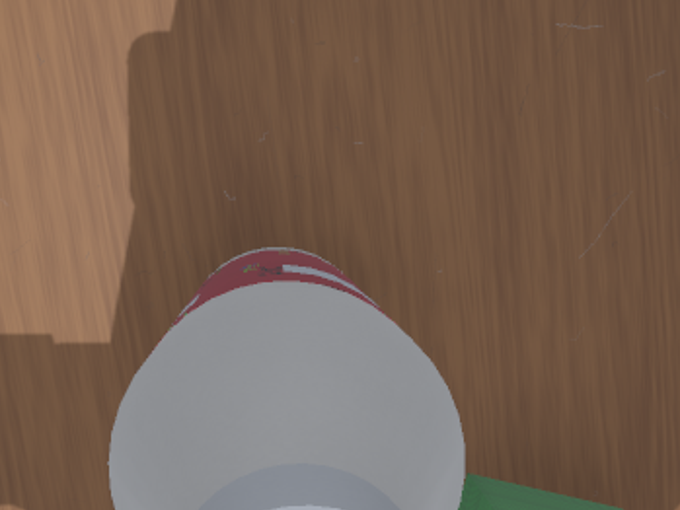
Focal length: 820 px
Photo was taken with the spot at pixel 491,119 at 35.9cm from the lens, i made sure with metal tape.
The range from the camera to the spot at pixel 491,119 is 35.9cm.
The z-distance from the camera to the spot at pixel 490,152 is 36cm.
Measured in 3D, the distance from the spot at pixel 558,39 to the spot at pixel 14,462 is 29.7cm.
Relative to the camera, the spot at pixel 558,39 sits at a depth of 35.9cm.
